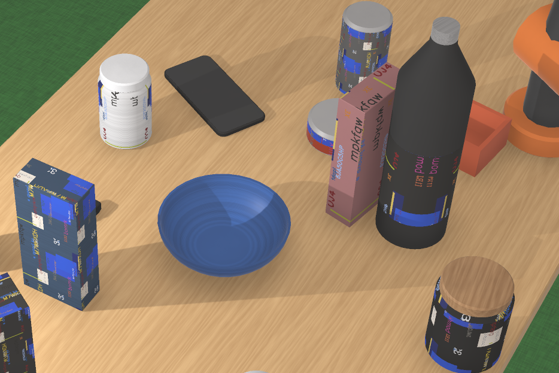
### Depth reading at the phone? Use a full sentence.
Along the camera's viewing axis, the phone is 1.92 meters out.

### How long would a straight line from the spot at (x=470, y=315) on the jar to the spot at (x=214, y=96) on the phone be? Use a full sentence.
Going straight from the spot at (x=470, y=315) on the jar to the spot at (x=214, y=96) on the phone covers 0.54 meters.

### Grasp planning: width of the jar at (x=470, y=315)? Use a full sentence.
The span of the jar at (x=470, y=315) from edge to edge is 0.08 meters.

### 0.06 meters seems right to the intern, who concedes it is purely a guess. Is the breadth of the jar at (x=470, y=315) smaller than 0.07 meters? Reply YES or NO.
NO.

